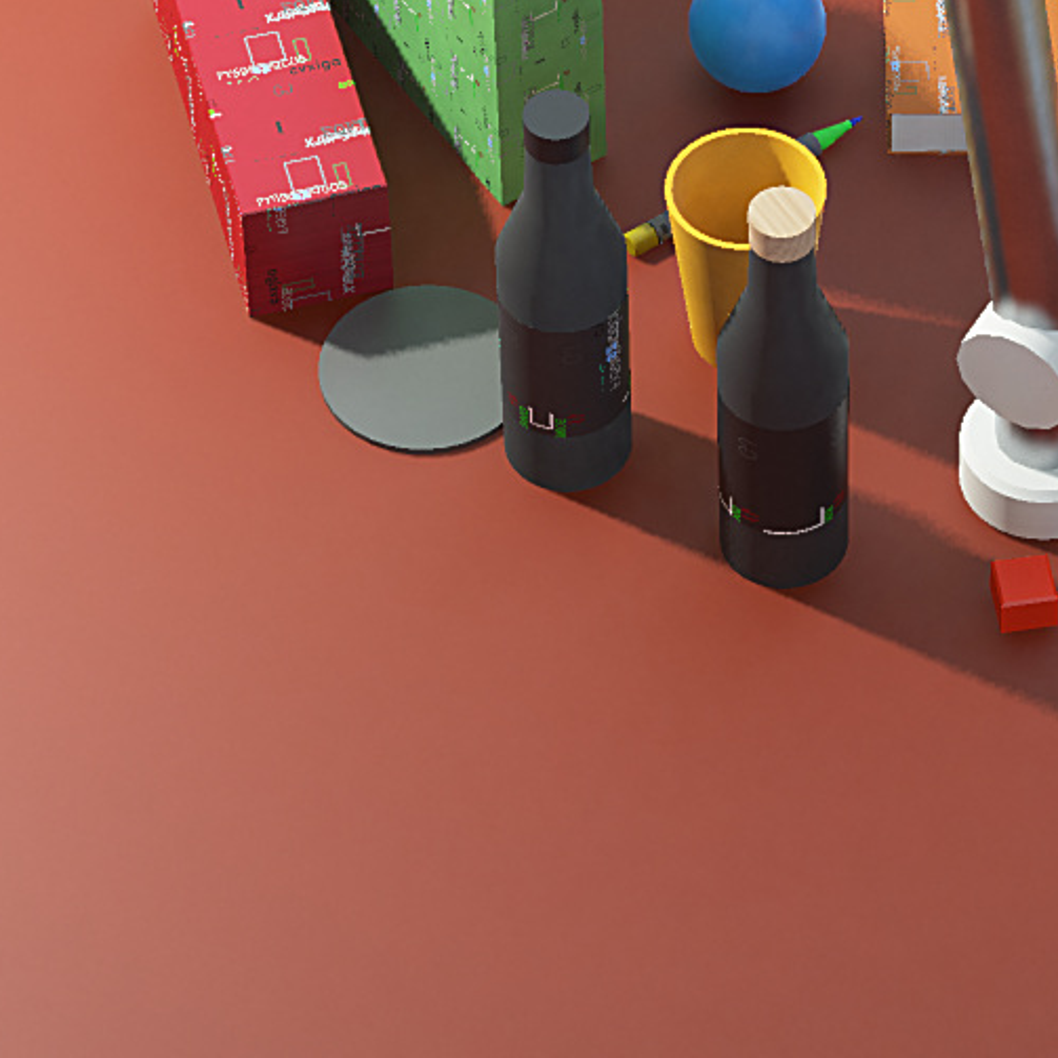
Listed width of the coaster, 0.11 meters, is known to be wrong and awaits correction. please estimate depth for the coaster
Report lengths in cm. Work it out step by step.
Real span ~ 8.5 cm
Edge pixels: (318, 370), (499, 370)
Span in pixels = 499 - 318 = 181 px
Focal length ~ 8390 px
Distance from the camera = focal length * real span / span in pixels = 8390 * 8.5 / 181 = 394.0 cm
